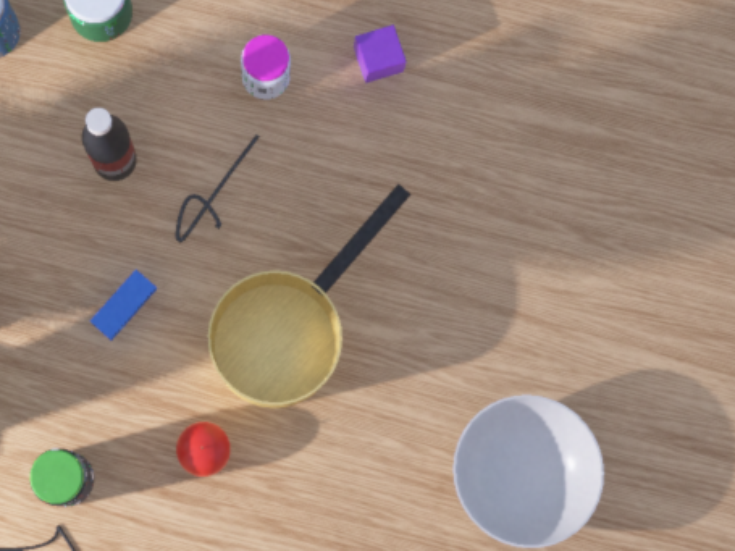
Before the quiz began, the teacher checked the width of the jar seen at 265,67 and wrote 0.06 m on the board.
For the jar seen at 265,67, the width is 0.06 m.
